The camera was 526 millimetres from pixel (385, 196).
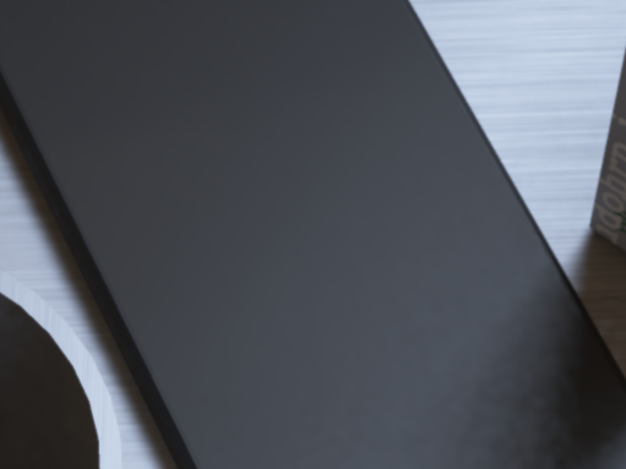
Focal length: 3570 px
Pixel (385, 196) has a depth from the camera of 526 millimetres.
